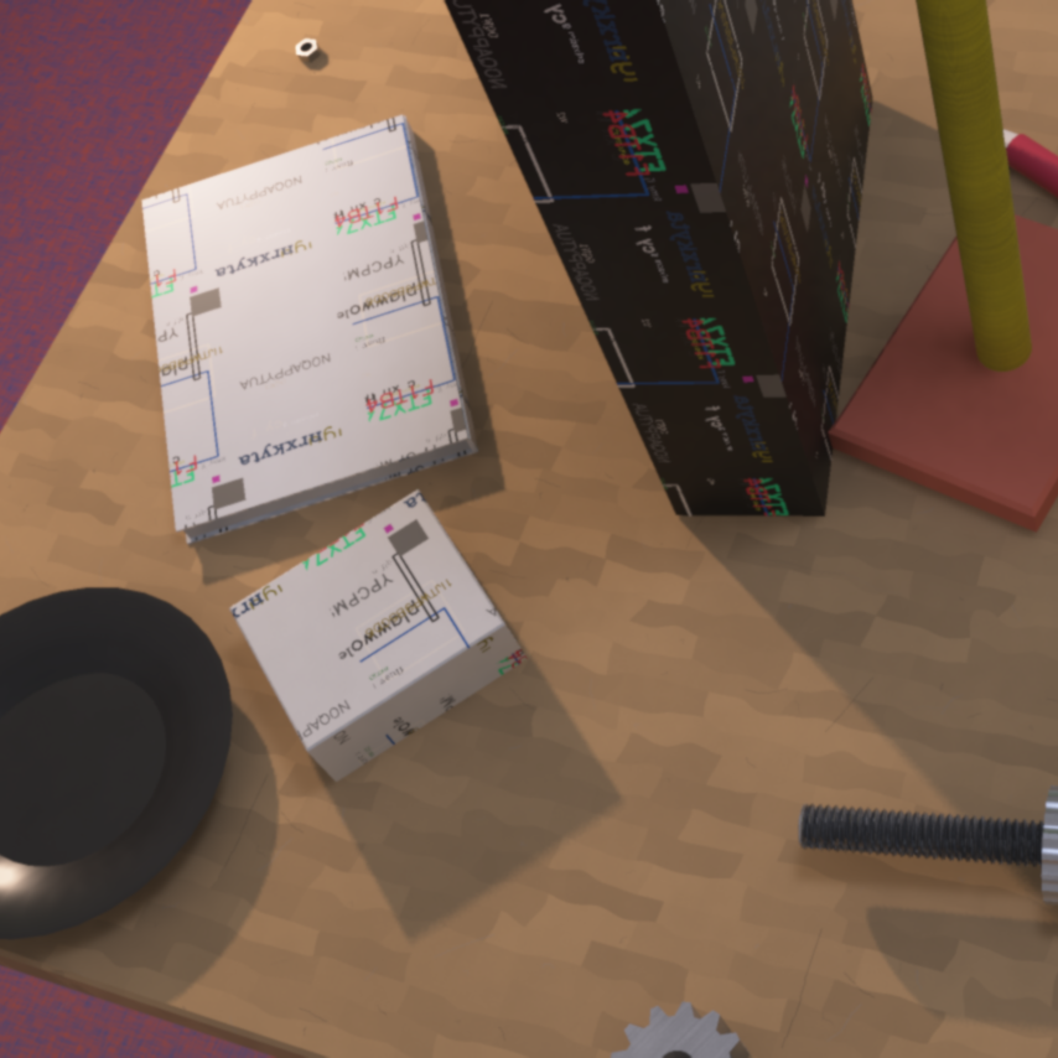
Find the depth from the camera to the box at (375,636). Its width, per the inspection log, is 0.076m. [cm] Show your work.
True size = 7.6 cm (as stated)
Opposite edges: (278, 697), (471, 573)
Apparent size = √((471 - 278)² + (697 - 573)²) = 229 px
Focal length ≈ 2020 px
Depth = focal length · true size / apparent size = 2020 · 7.6 / 229 = 67.0 cm
